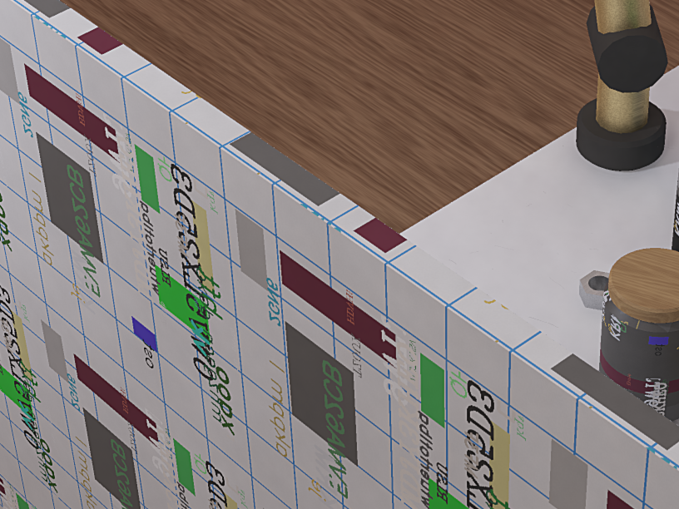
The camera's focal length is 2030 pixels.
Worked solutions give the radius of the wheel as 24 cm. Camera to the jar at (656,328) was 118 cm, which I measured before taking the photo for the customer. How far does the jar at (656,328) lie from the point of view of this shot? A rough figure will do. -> 118 cm
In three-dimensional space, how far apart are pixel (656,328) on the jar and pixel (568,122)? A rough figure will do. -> 120 cm
